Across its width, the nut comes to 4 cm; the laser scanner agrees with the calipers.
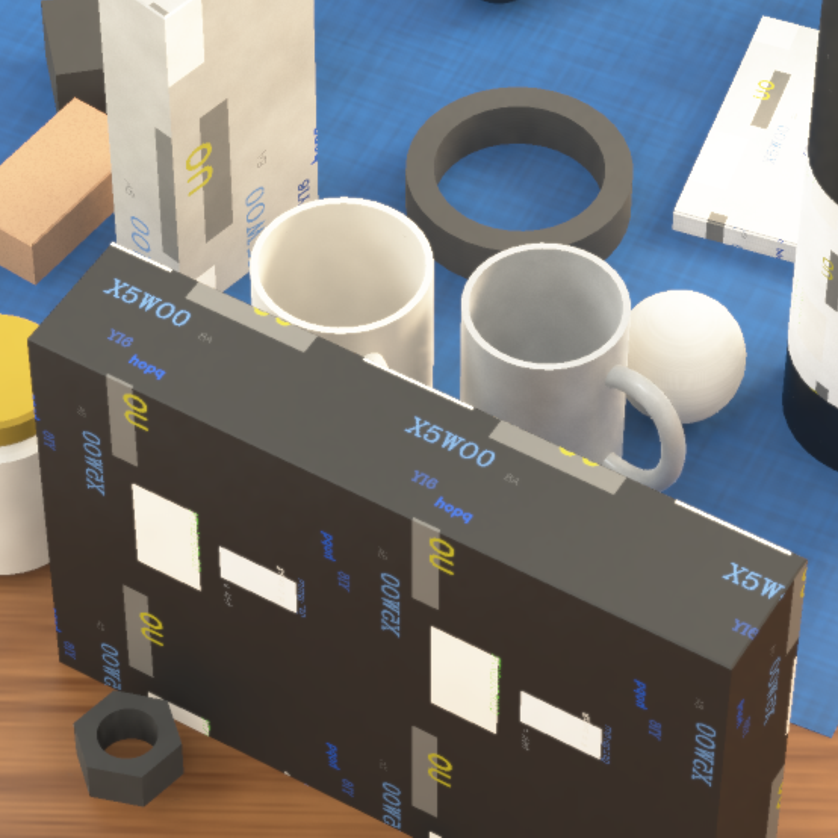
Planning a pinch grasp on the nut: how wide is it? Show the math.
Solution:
Real size ≈ 4.0 cm (given)
No estimate is needed, so the answer is 4.0 cm.
